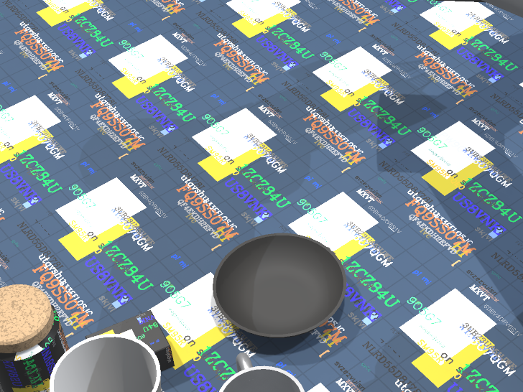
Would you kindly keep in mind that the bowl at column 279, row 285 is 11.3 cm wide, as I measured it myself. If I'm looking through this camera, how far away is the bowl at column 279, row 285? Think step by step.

Physical size ≈ 11.3 cm (as stated)
Opposite edges: (213, 285), (345, 285)
Size in the image = 345 − 213 = 132 px
Focal length ≈ 1070 px
Depth = focal length × physical size ÷ size in the image = 1070 × 11.3 ÷ 132 = 91.6 cm
